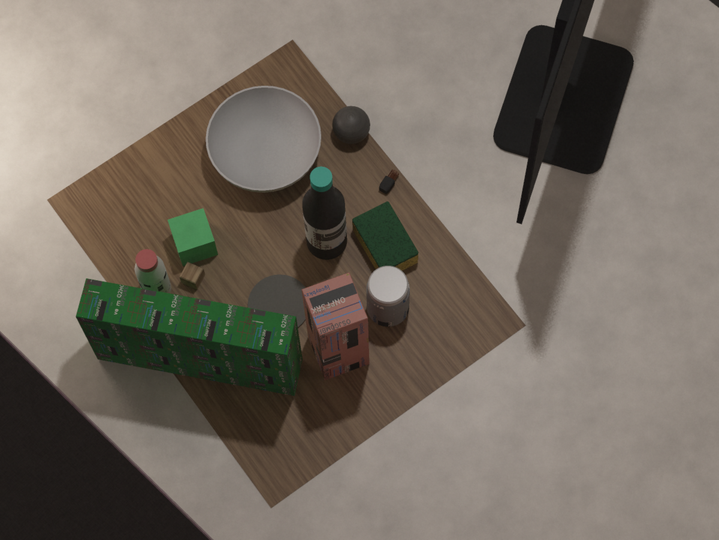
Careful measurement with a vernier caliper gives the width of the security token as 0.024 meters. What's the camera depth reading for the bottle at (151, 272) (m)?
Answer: 2.39 meters.
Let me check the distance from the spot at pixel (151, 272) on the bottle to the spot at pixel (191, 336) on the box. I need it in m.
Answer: 0.17 meters.
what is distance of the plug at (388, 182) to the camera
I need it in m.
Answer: 2.53 meters.
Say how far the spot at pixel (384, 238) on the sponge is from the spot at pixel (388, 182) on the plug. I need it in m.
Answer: 0.1 meters.
